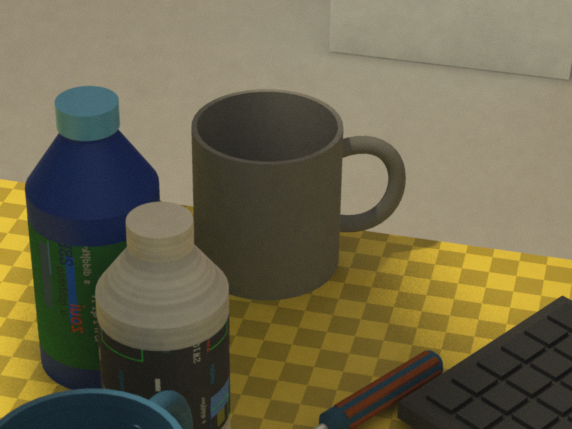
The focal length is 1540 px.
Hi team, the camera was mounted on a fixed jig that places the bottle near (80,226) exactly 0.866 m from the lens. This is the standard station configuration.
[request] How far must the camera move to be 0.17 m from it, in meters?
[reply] 0.696
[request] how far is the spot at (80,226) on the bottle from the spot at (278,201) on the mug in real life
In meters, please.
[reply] 0.154
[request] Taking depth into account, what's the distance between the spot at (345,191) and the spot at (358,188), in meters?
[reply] 0.024
